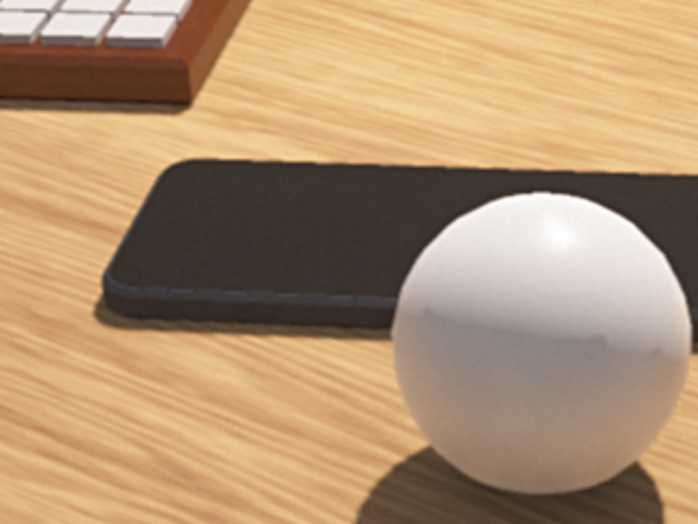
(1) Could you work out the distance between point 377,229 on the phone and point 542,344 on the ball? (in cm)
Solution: about 12.2 centimetres
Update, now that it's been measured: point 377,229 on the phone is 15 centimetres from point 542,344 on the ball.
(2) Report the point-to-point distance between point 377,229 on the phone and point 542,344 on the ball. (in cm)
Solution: 15 centimetres
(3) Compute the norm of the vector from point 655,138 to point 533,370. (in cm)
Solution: about 23.1 centimetres
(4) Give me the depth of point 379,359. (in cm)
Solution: about 50.6 centimetres
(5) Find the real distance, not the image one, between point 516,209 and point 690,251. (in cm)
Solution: about 11.9 centimetres
